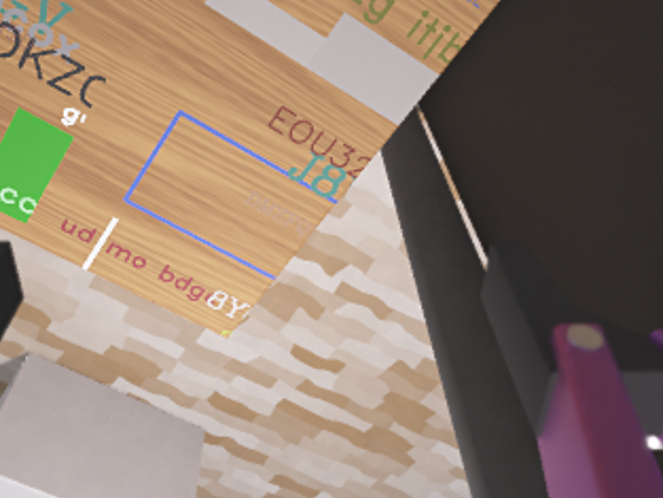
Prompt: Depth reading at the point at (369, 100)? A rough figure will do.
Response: About 0.33 m

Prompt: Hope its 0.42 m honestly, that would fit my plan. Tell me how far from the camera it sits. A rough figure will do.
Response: About 0.33 m

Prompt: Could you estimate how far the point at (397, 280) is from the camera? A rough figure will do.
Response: About 1.57 m

